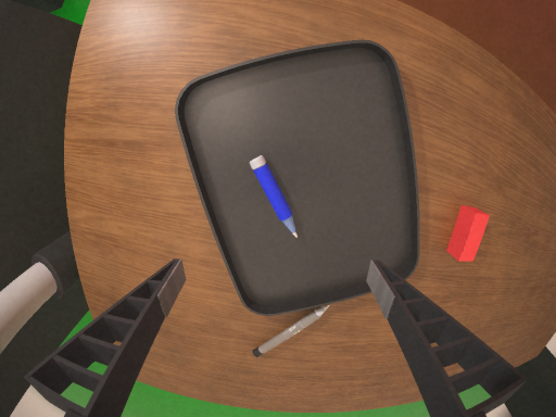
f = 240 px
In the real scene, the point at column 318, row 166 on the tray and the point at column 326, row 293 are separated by 155 mm, point to point.
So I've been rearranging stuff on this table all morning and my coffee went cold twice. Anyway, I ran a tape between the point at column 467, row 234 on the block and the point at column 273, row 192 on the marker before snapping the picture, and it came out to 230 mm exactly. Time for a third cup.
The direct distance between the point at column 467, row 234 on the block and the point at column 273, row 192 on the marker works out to 230 mm.
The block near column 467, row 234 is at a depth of 221 mm.
